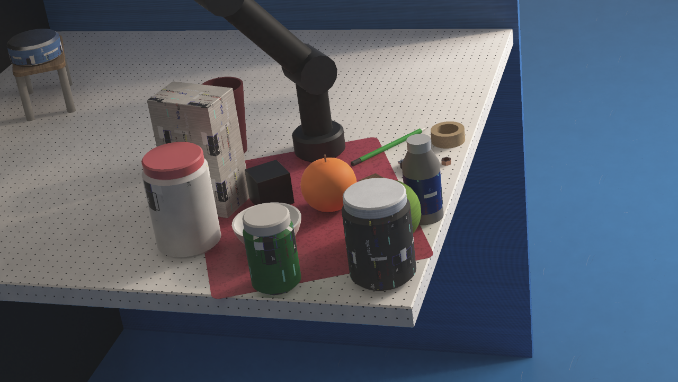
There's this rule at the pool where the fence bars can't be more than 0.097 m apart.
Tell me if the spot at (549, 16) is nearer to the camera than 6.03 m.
yes

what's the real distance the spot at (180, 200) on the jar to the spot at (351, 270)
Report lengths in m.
approximately 0.23 m

